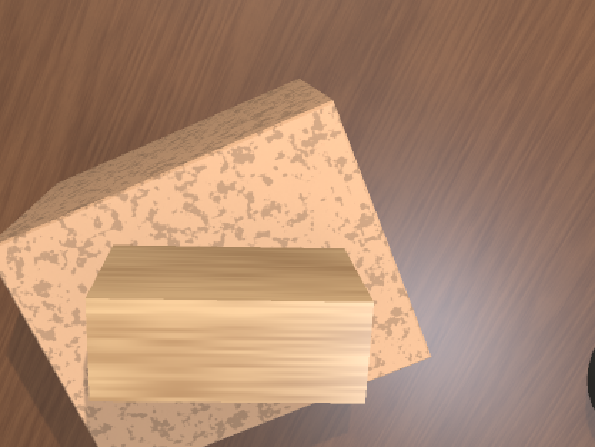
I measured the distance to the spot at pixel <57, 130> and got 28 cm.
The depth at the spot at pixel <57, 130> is 28 cm.
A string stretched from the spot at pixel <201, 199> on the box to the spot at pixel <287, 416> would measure 17 cm.
